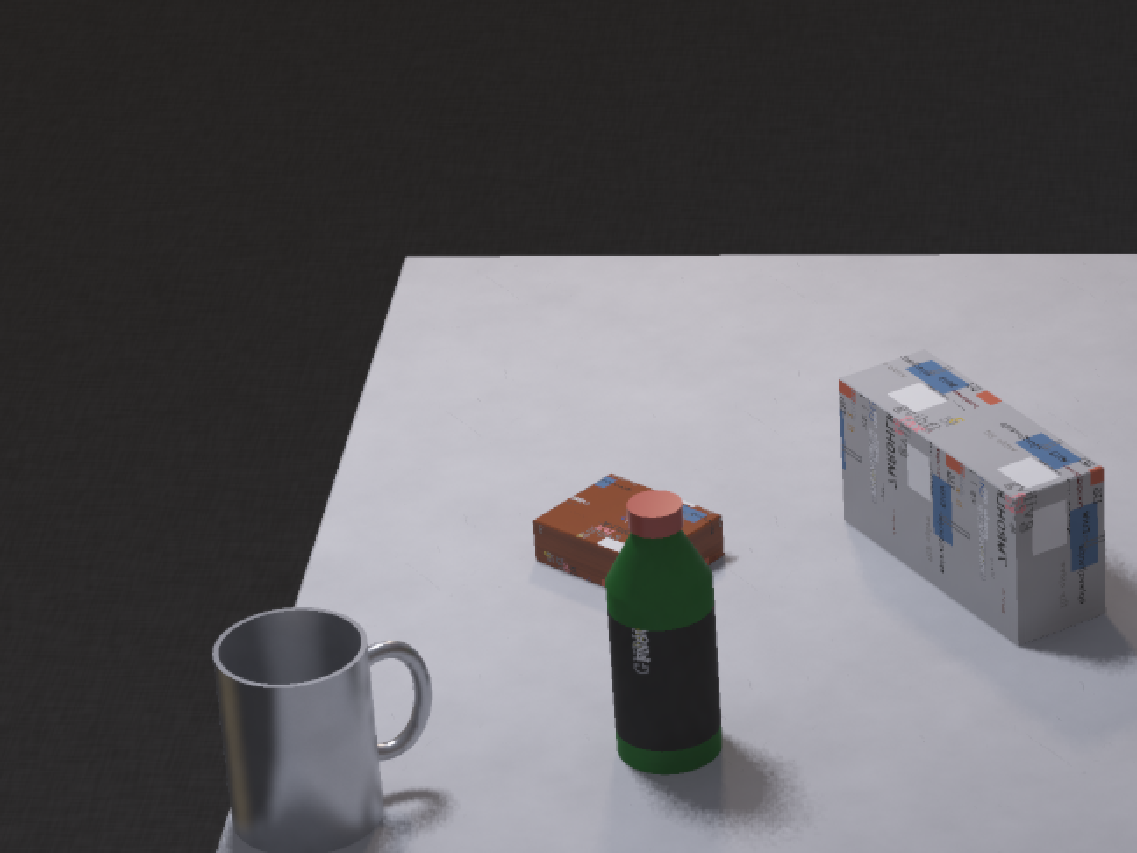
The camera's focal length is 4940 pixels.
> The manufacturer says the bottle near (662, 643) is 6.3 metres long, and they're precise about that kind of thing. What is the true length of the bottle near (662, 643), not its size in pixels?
Roughly 0.16 metres. The 6.3 metres figure must have the wrong number or unit.
